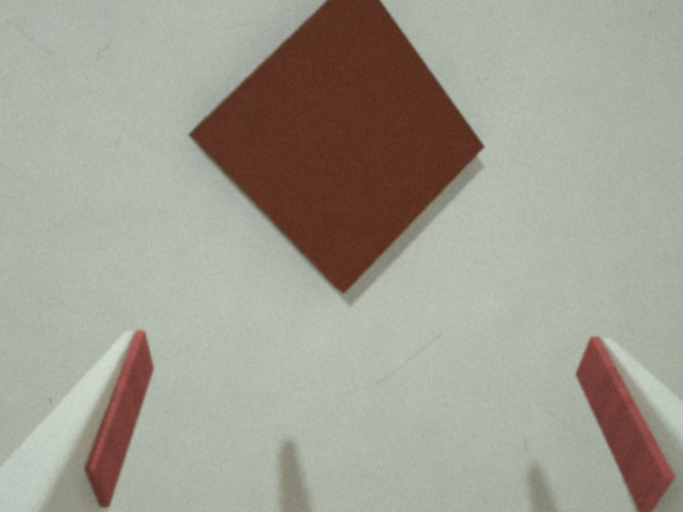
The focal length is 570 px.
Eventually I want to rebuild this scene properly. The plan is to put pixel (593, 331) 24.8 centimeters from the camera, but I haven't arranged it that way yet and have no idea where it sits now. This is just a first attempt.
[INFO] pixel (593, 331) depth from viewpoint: 27.5 centimeters
